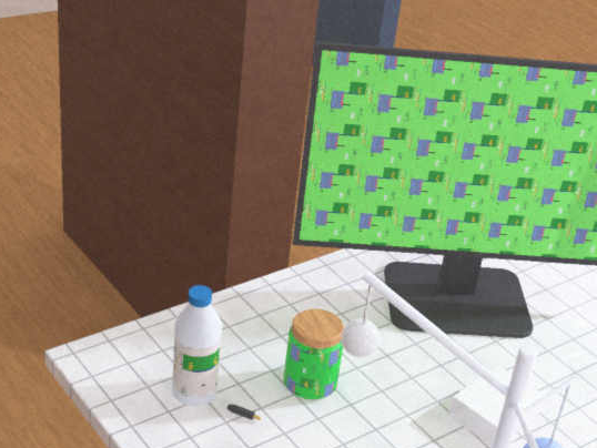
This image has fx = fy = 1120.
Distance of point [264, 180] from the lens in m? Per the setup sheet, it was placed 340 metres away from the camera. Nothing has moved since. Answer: About 2.48 metres, going by the photo. Is 340 metres a typo?
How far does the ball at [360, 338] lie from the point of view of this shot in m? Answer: 1.21 metres
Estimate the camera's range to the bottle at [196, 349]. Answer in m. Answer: 1.44 metres
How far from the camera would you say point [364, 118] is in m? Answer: 1.56 metres
